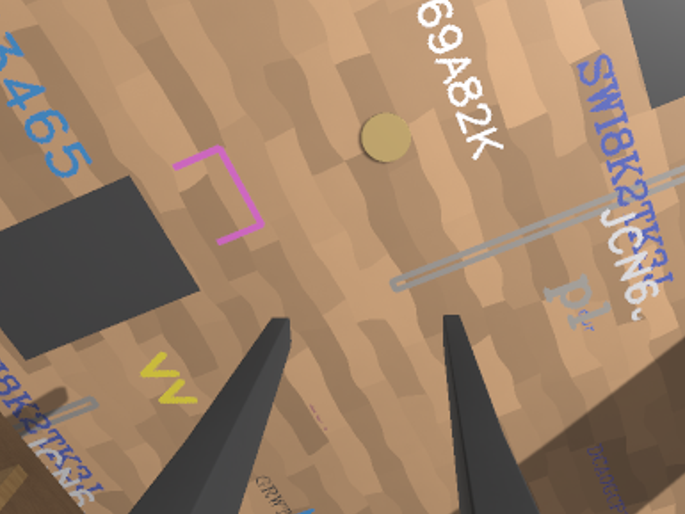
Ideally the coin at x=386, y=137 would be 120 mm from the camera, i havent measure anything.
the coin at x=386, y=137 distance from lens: 290 mm.
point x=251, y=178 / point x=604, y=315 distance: 214 mm.
